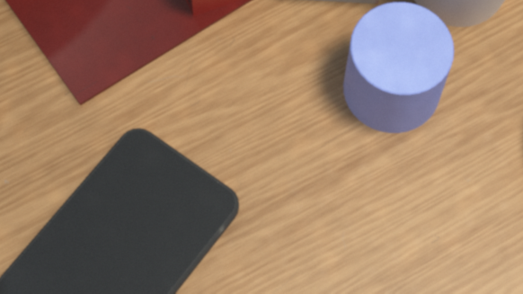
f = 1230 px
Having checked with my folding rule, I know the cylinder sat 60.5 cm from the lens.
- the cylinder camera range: 60.5 cm
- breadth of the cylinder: 4.9 cm
